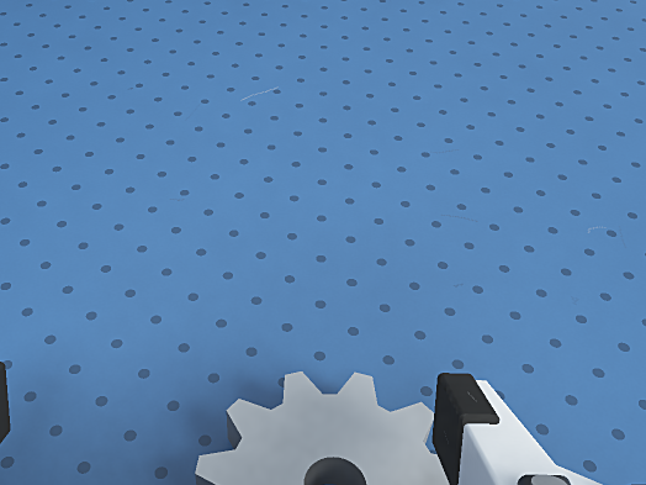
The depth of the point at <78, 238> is 198 millimetres.
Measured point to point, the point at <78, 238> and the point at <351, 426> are 99 millimetres apart.
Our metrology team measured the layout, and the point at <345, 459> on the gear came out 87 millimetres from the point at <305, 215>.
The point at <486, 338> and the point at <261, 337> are 57 millimetres apart.
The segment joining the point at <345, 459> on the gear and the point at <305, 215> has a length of 87 millimetres.
